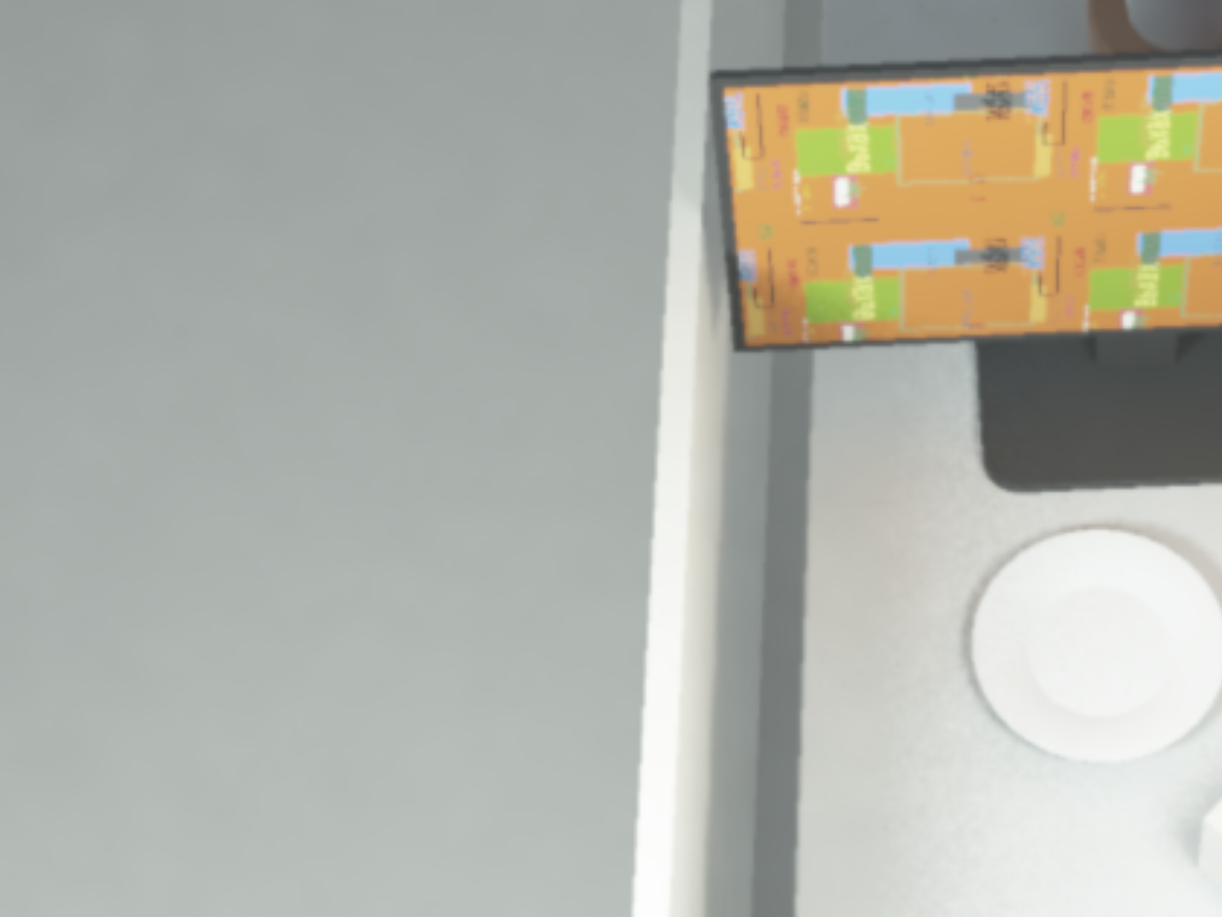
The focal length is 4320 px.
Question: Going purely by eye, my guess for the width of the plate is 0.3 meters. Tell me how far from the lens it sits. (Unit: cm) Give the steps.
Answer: Real size ≈ 16.9 cm
Edges: (1013, 560), (1186, 733)
Apparent size = √((1186 - 1013)² + (733 - 560)²) = 245 px
Depth = focal length × real size / apparent size = 4320 × 16.9 / 245 = 298.0 cm
